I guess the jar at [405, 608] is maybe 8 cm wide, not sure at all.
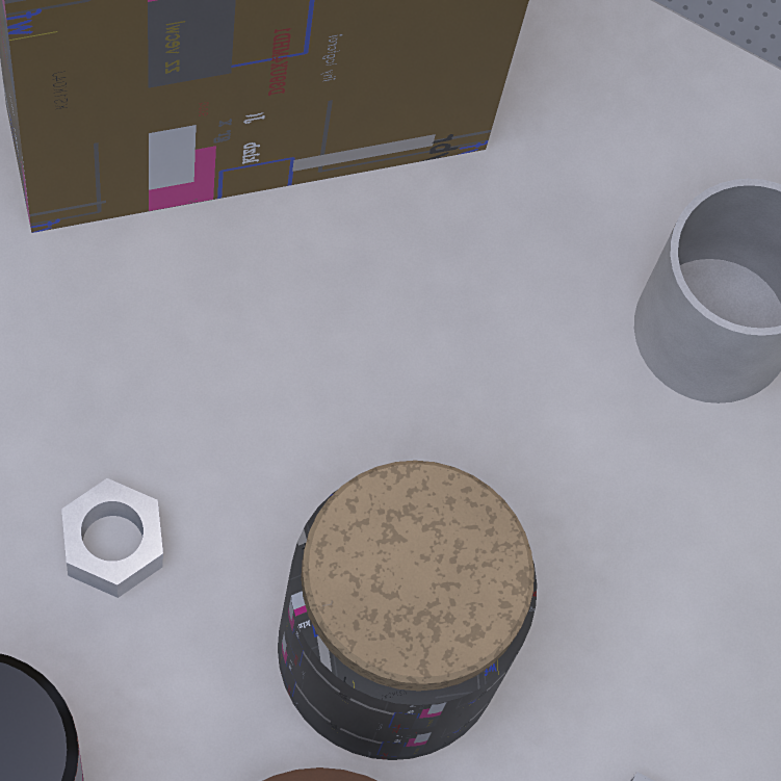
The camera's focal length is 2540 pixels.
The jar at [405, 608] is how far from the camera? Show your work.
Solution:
Physical size ~ 8.7 cm
Opposite edges: (288, 581), (524, 640)
Apparent size = sqrt((524 - 288)**2 + (640 - 581)**2) = 243 px
Distance from the camera = focal length * physical size / apparent size = 2540 * 8.7 / 243 = 90.9 cm
